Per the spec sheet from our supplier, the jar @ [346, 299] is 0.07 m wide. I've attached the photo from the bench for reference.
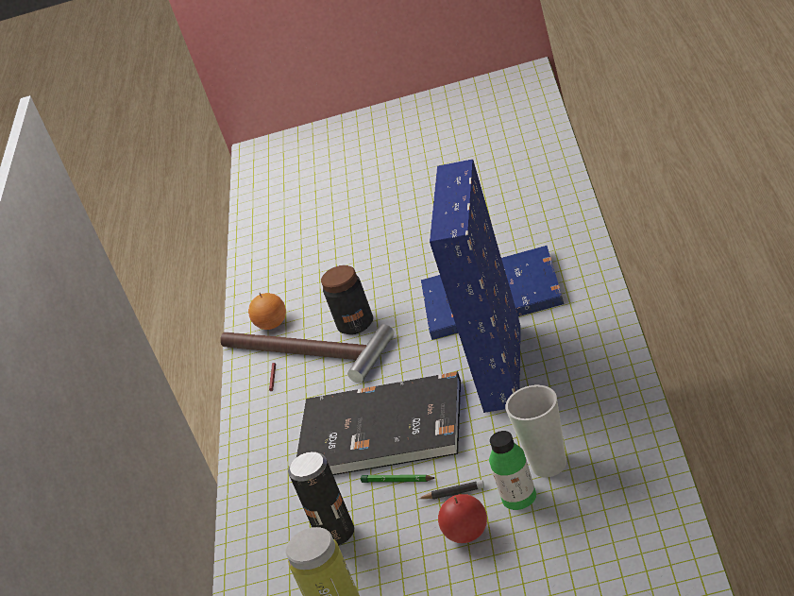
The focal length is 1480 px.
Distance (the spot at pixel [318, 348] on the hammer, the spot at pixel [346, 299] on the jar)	0.1 m
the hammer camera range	2.75 m
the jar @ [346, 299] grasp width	0.07 m
